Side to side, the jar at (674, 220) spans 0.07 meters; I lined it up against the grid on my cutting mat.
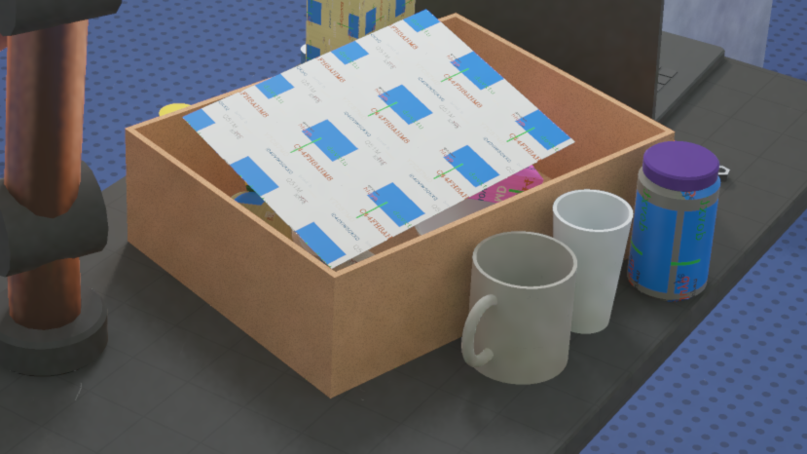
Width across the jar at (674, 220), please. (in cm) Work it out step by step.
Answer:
Physical span: about 7.0 cm (given)
No estimate is needed, so the answer is 7.0 cm.
